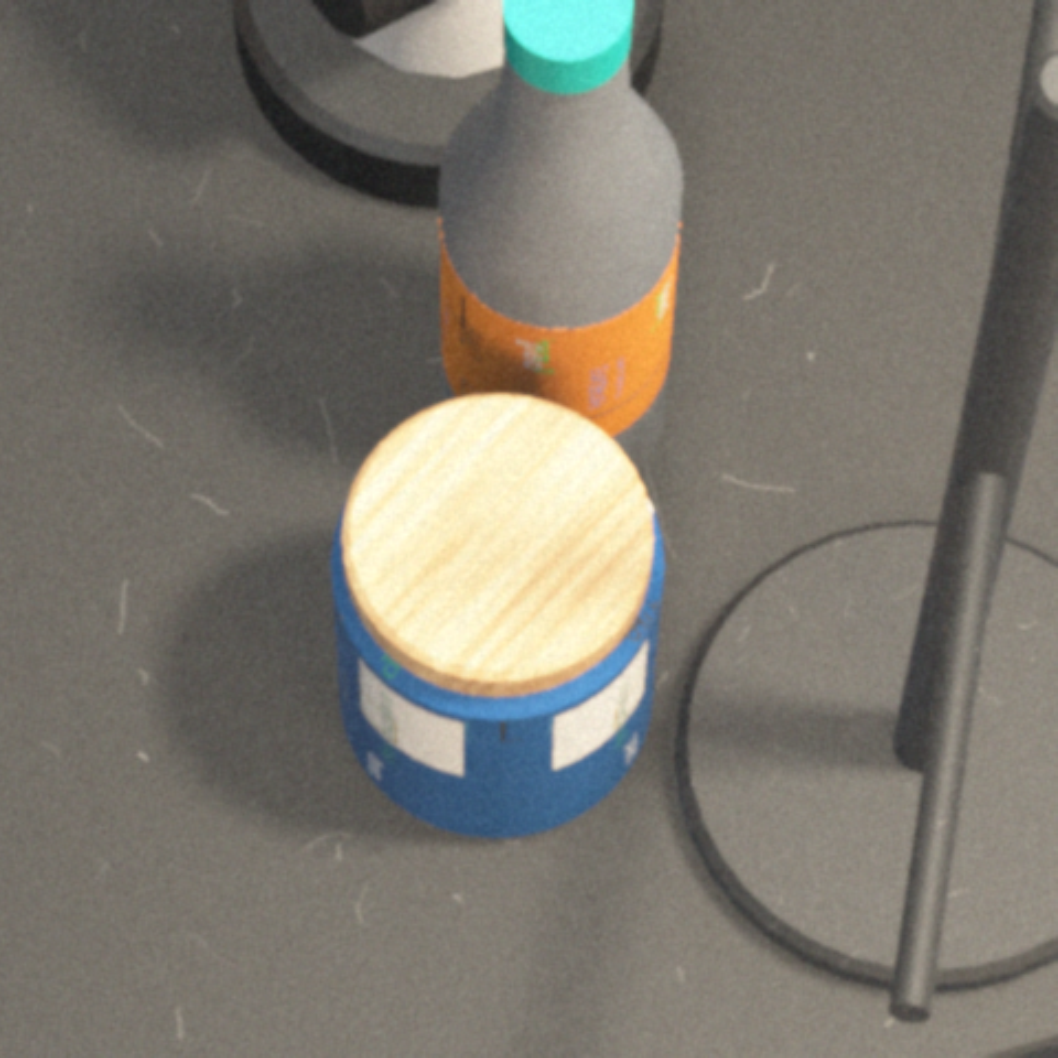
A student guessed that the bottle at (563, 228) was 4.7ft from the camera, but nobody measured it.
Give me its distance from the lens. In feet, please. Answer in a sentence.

The bottle at (563, 228) has a depth from the camera of 4.2ft.

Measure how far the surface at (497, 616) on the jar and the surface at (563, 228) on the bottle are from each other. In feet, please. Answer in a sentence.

The distance from the surface at (497, 616) on the jar to the surface at (563, 228) on the bottle is 0.3ft.

